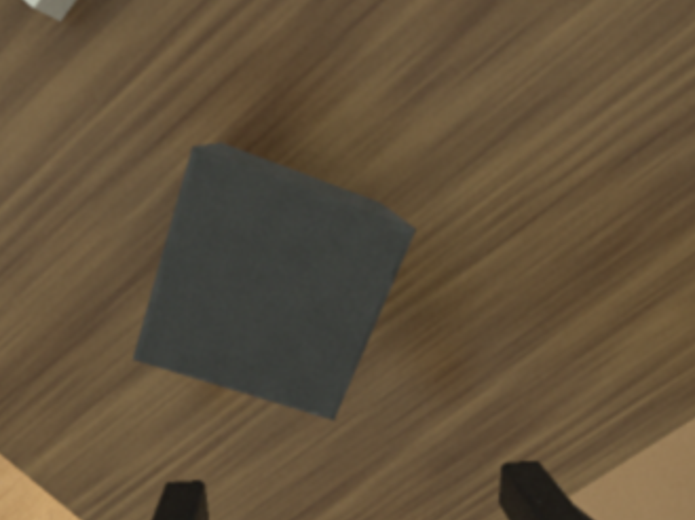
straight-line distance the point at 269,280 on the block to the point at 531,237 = 0.073 m
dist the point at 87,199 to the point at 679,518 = 0.39 m
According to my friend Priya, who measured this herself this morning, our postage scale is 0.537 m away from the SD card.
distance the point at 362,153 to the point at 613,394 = 0.095 m
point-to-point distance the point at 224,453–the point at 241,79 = 0.094 m
